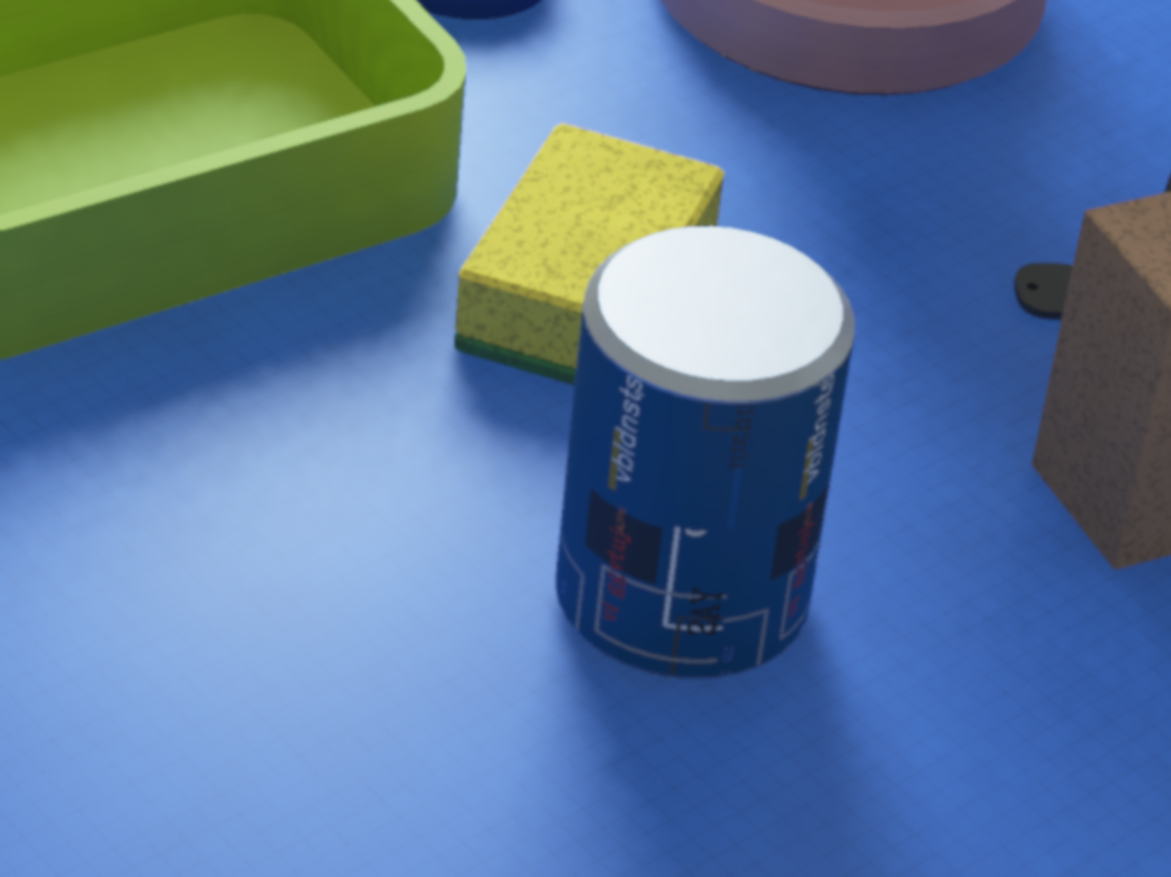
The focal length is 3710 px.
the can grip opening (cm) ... 7.3
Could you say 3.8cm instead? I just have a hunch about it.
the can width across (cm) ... 7.3
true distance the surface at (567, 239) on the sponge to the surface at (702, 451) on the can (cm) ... 17.5
